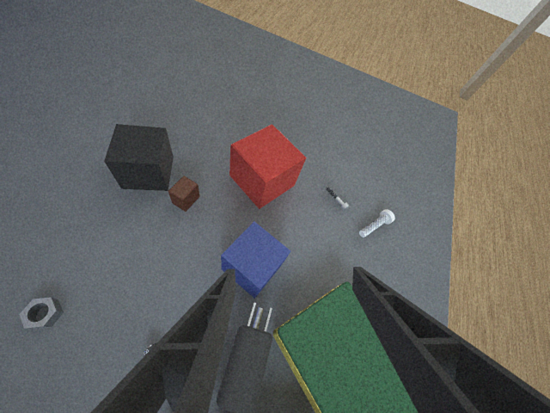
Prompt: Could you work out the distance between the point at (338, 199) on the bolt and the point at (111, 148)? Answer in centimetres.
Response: 21.9 centimeters

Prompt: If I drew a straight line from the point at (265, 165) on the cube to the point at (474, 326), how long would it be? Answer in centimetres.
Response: 148 centimeters

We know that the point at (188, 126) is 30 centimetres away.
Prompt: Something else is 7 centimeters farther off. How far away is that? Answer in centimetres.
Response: 37 centimeters

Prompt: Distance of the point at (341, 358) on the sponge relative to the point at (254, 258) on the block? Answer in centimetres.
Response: 9.4 centimeters

